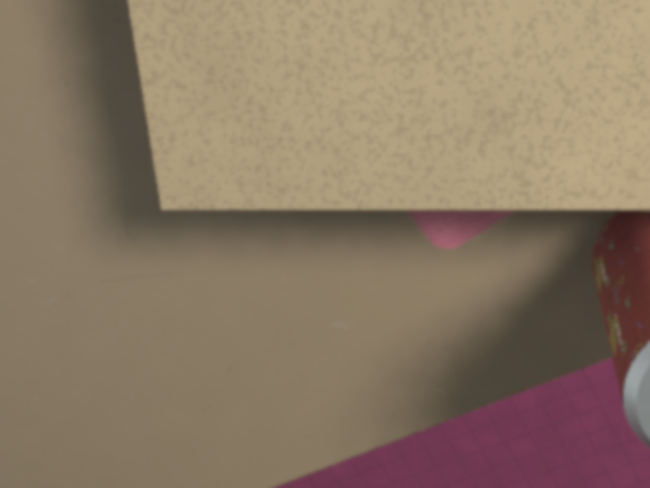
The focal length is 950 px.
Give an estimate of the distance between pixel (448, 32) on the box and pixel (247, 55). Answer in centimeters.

7.6

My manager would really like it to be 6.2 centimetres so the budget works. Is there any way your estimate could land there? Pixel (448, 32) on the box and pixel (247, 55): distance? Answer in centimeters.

7.6

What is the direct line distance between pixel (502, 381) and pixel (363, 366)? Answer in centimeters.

7.1

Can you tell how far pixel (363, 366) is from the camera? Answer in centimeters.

48.4

